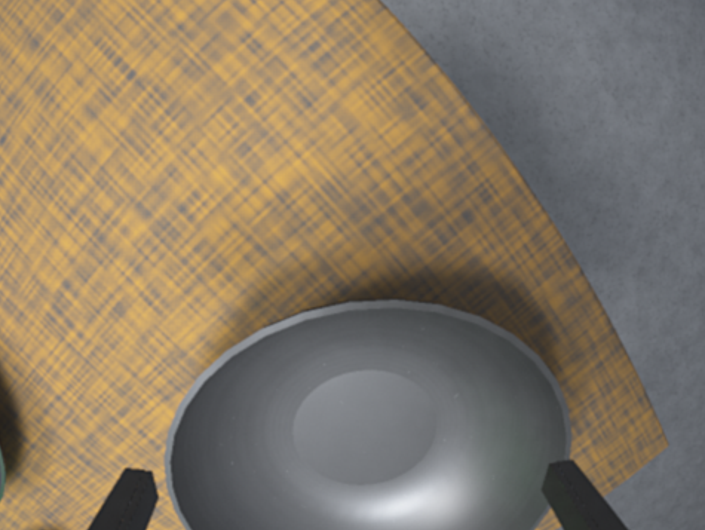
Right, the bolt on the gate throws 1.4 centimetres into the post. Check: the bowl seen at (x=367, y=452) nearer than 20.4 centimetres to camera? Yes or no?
No
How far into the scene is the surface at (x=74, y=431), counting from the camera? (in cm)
24.4
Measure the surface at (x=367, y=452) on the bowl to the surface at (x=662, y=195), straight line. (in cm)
129.4
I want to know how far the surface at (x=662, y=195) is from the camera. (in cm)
115.4
